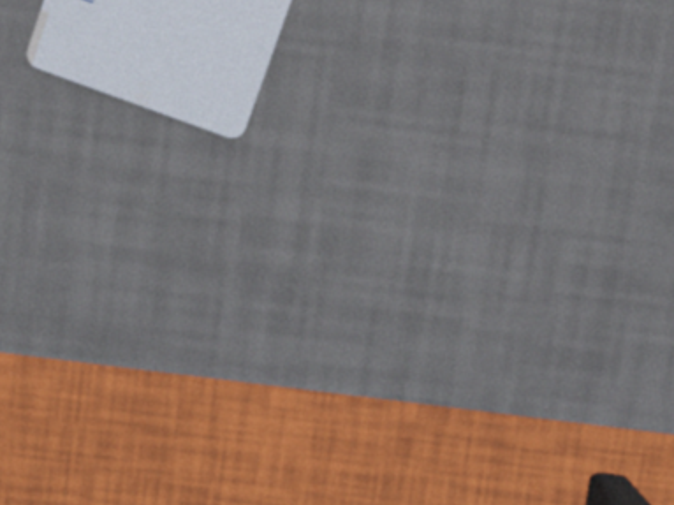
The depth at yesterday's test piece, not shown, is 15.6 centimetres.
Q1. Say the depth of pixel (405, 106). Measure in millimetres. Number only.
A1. 287

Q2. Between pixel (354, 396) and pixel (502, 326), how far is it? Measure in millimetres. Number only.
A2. 39

